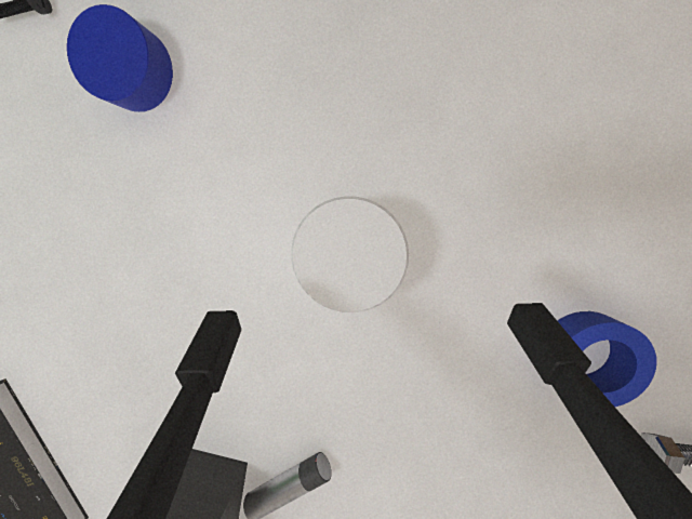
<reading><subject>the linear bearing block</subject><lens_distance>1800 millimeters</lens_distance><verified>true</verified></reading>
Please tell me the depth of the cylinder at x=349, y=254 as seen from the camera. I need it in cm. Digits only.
14.2
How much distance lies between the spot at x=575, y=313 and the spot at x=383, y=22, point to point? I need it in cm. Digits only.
20.3
